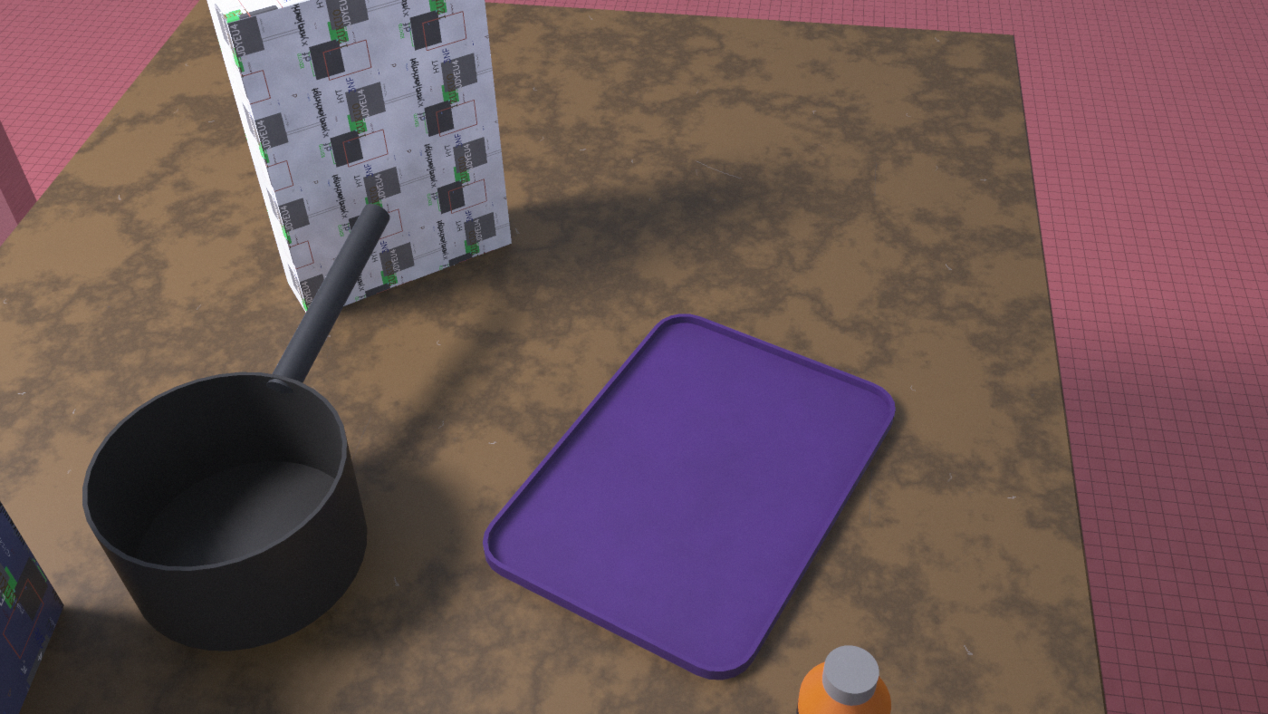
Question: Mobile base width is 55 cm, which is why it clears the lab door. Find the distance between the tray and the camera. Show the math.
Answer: Real size ~ 21.4 cm
Edges: (580, 416), (815, 554)
Size in the image = sqrt((815 - 580)**2 + (554 - 416)**2) = 273 px
Focal length ~ 1210 px
Distance = focal length * real size / size in the image = 1210 * 21.4 / 273 = 94.8 cm
